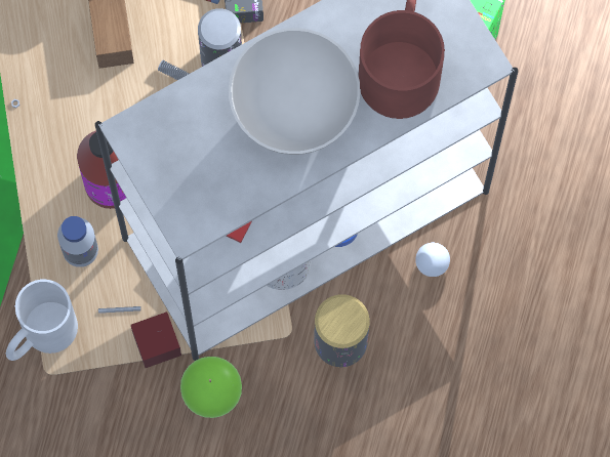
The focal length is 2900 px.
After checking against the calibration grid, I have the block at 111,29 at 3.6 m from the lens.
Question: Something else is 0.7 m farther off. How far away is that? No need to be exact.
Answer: 4.3 m

